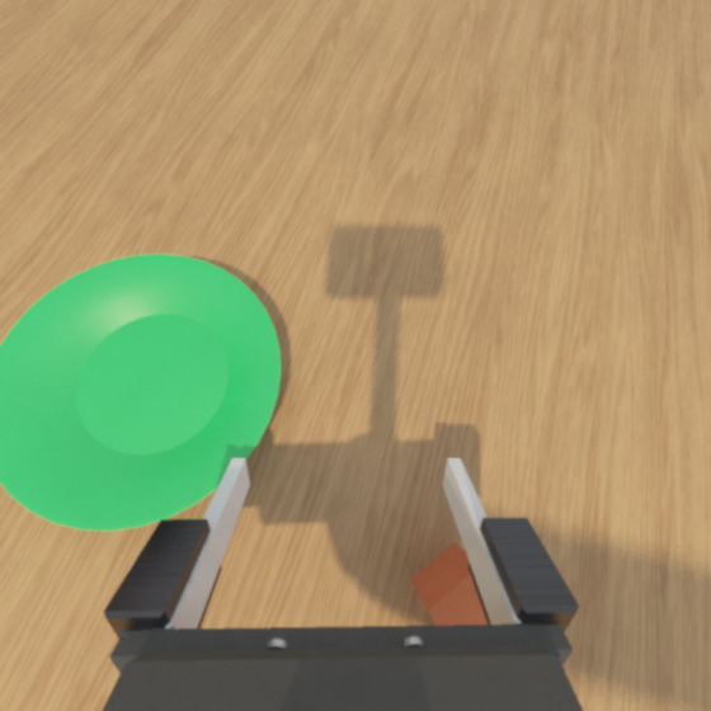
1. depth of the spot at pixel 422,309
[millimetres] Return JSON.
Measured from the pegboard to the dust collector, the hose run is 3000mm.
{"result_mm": 192}
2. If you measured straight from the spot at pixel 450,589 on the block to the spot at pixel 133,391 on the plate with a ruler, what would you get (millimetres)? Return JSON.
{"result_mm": 182}
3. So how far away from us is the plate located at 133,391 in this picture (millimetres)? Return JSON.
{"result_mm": 161}
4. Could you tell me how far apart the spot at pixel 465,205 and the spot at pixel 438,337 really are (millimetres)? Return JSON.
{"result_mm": 109}
